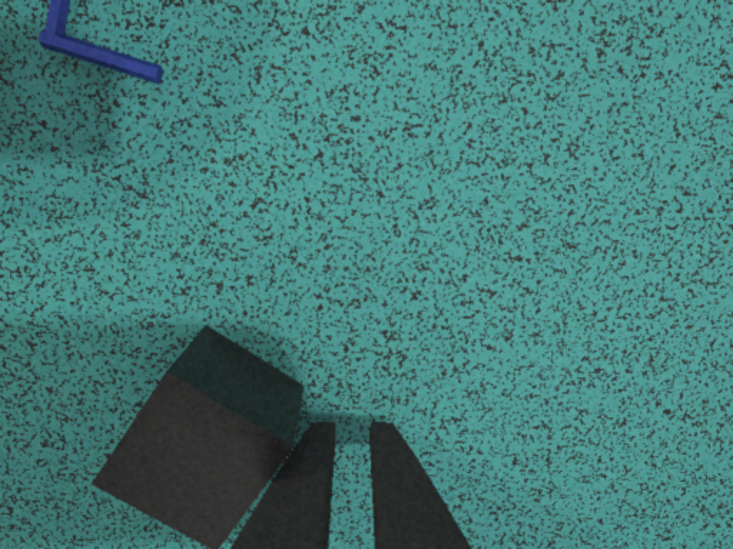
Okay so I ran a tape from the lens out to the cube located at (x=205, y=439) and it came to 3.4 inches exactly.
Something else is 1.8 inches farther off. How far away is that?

5.2 inches

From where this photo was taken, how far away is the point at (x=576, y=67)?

3.9 inches

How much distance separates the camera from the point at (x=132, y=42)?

3.8 inches

